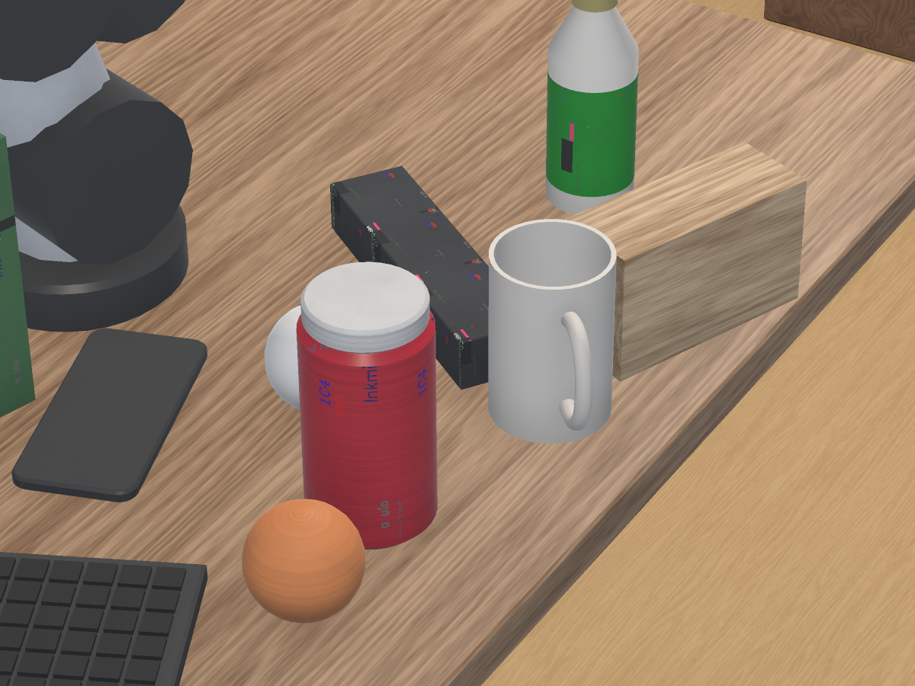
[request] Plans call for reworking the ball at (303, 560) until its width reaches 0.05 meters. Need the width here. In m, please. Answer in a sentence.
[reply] Width-wise, the ball at (303, 560) comes in at 0.07 meters.
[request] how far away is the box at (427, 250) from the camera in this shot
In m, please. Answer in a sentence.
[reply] The camera sees the box at (427, 250) at a depth of 1.79 meters.
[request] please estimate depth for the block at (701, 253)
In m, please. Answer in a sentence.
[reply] Along the camera's viewing axis, the block at (701, 253) is 1.72 meters out.
